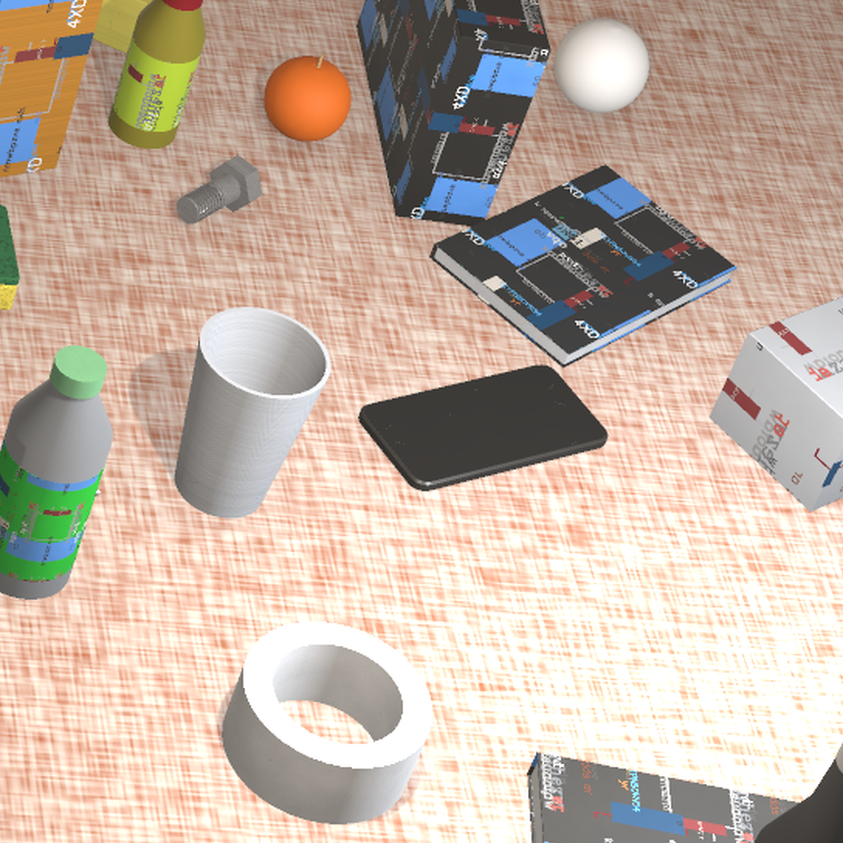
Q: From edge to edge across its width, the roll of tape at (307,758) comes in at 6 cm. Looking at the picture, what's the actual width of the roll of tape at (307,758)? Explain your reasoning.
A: Actual size = 6.0 cm (from the question)
There's nothing to calculate: the width is 6.0 cm.
